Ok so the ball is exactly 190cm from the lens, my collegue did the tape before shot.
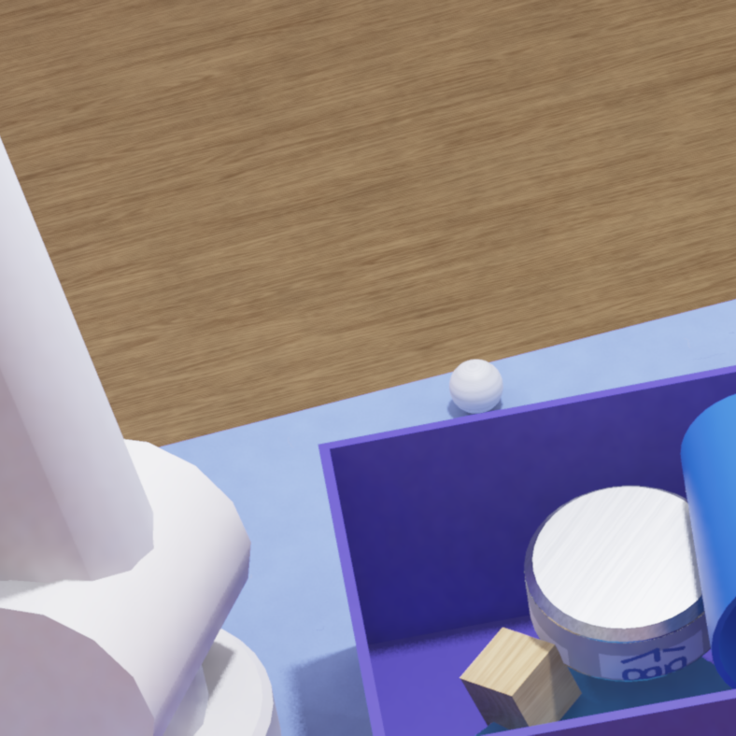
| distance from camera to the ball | 190cm |
